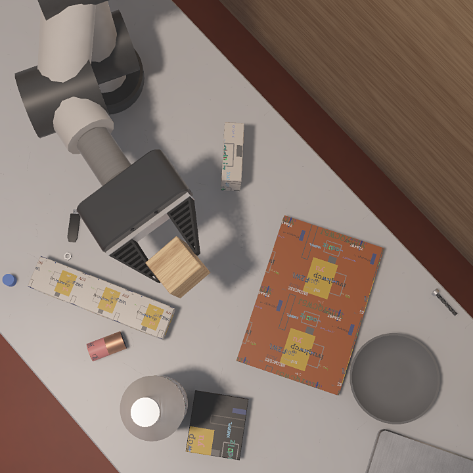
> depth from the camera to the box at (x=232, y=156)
around 119.4 cm
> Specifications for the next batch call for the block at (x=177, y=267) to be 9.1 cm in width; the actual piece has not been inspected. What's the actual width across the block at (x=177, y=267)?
around 4.9 cm
